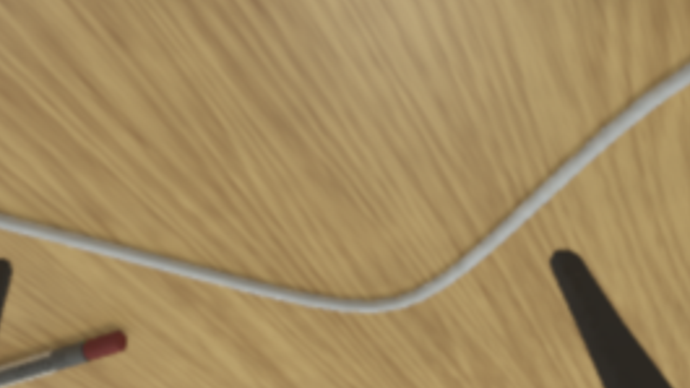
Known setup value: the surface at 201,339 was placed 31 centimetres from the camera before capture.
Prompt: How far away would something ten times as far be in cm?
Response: That would be 310 centimetres.

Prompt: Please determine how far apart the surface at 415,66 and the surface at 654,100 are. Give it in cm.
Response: 6.9 centimetres

